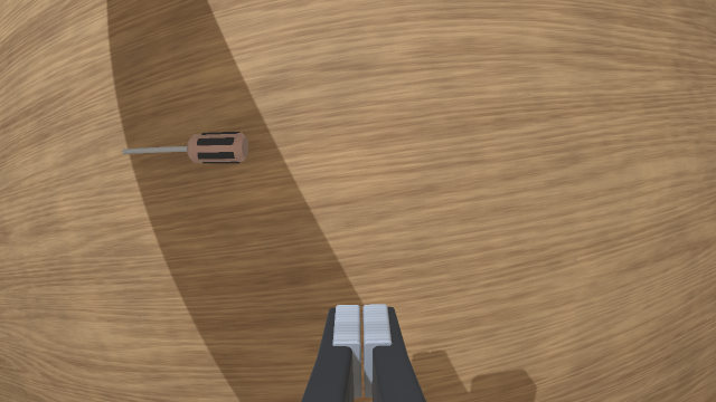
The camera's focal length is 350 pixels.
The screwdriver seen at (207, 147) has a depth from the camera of 22.2 centimeters.
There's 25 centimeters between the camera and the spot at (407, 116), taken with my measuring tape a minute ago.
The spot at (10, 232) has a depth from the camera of 27.2 centimeters.
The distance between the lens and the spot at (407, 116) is 25 centimeters.
